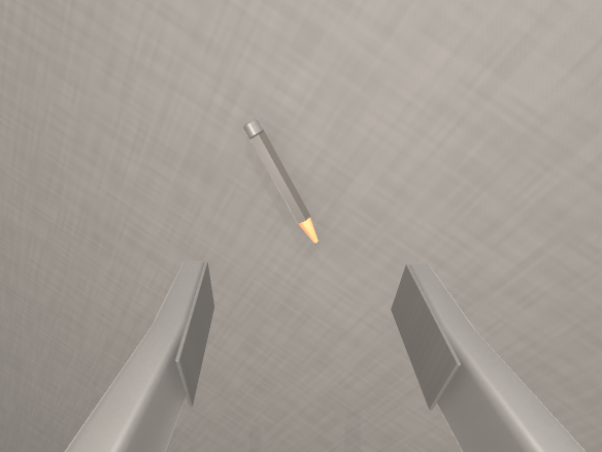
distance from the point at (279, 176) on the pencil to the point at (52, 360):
33.1 cm
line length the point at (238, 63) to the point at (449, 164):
12.3 cm
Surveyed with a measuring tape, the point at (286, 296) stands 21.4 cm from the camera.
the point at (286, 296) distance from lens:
21.4 cm
